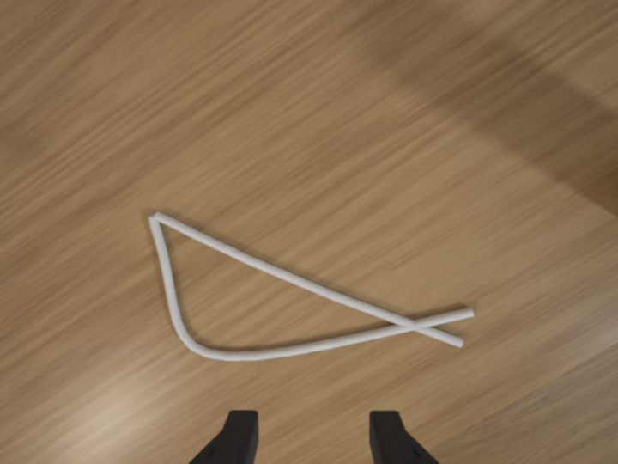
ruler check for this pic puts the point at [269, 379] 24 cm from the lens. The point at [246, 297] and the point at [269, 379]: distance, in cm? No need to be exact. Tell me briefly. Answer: Straight line: 5 cm.
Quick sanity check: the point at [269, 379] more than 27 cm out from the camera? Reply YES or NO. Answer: NO
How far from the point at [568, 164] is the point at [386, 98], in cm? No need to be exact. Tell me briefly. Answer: It comes to 11 cm.
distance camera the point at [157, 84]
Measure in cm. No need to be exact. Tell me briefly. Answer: Depth: 23 cm.
